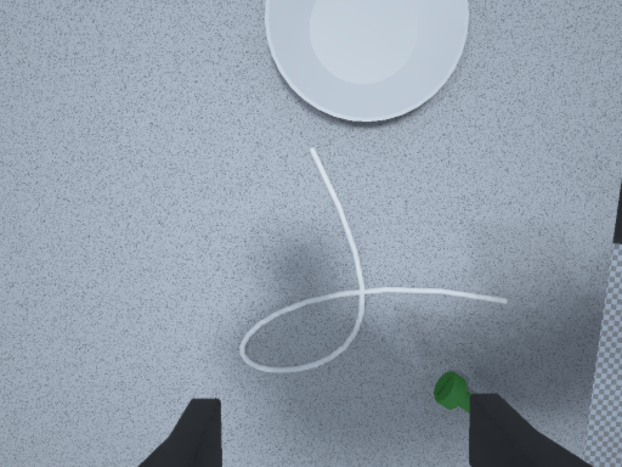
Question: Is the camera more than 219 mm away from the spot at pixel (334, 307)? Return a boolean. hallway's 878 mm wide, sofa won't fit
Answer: True

